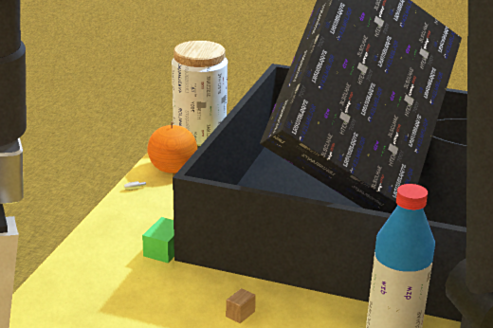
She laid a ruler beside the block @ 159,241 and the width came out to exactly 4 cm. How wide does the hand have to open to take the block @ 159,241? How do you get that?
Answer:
Actual span ≈ 4.0 cm (as stated)
Answer: 4.0 cm
